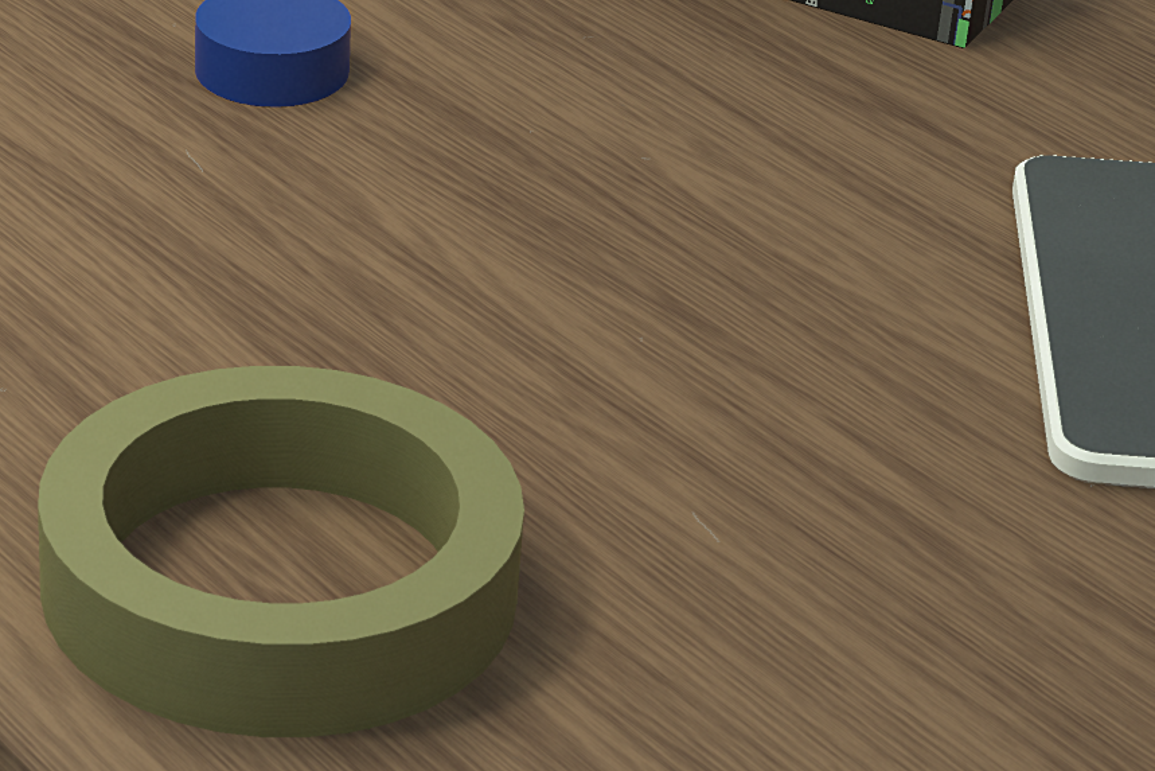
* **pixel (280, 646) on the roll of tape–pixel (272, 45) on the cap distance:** 275 mm
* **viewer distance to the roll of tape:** 661 mm
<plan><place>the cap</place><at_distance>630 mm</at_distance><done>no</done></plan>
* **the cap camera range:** 890 mm
